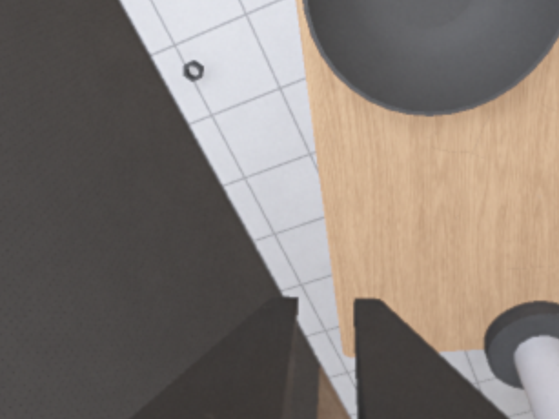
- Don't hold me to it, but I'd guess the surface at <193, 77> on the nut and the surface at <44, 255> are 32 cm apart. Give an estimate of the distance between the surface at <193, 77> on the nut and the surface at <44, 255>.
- 40.2 cm
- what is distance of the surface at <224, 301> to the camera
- 110.6 cm
